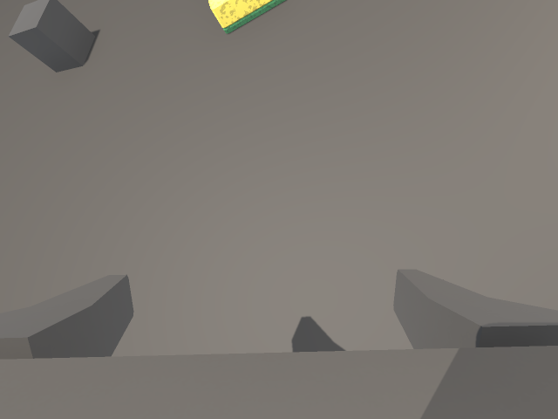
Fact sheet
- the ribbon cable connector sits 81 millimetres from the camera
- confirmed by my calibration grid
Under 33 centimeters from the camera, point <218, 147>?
Yes.
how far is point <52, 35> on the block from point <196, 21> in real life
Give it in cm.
17.1
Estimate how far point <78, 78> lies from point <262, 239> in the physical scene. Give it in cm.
34.2
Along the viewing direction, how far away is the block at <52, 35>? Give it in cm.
37.7
